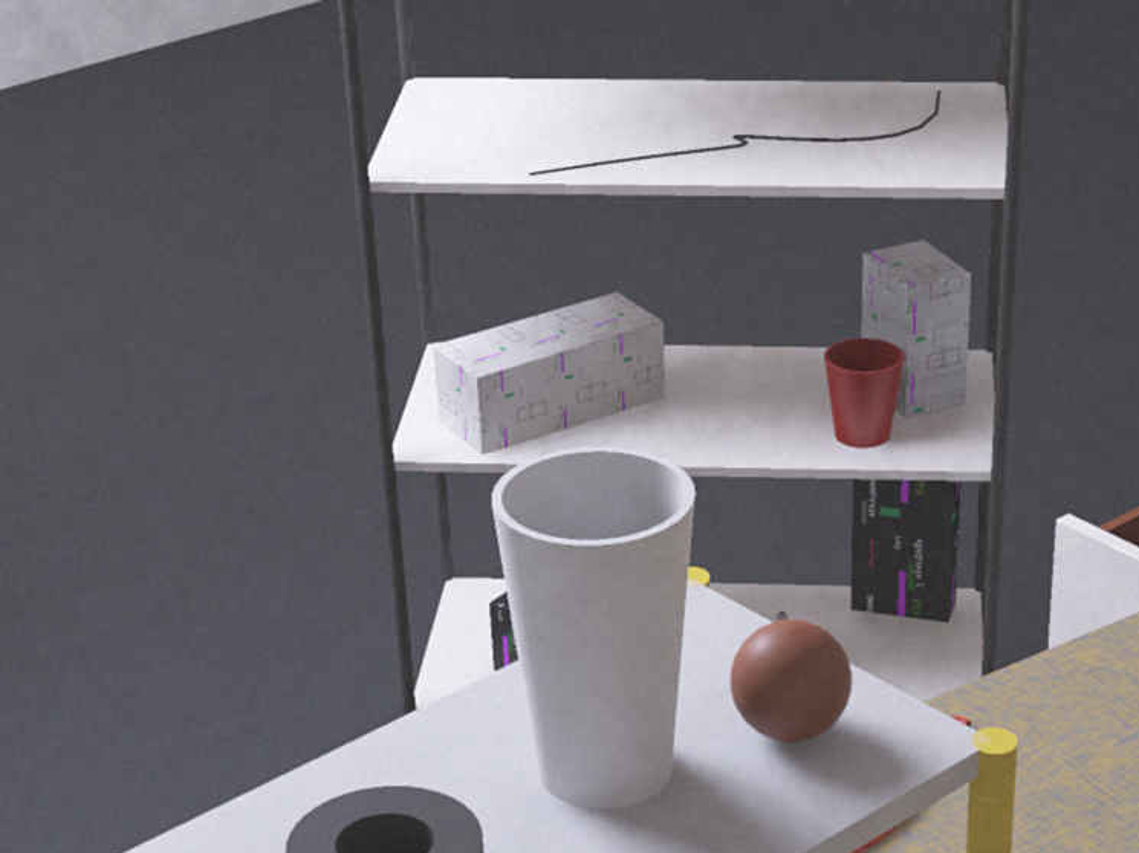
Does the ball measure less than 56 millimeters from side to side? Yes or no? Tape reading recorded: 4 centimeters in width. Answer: Yes.
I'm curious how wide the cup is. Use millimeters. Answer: 53 millimeters.
